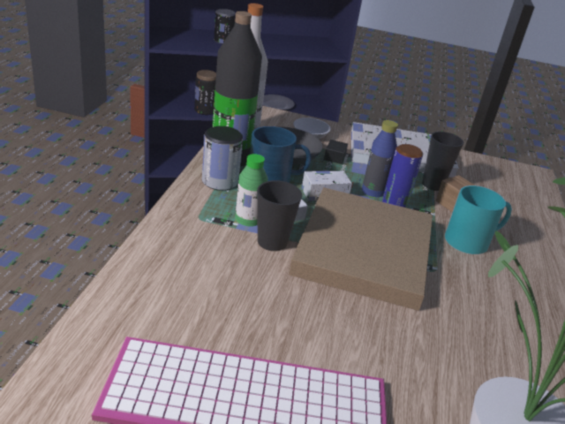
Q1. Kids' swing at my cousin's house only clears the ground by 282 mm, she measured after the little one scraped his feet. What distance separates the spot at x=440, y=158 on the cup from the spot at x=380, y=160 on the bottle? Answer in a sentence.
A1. Measured point to point, the spot at x=440, y=158 on the cup and the spot at x=380, y=160 on the bottle are 145 mm apart.

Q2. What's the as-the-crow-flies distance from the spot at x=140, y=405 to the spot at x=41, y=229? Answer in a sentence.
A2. The vector from the spot at x=140, y=405 to the spot at x=41, y=229 has a length of 1843 mm.

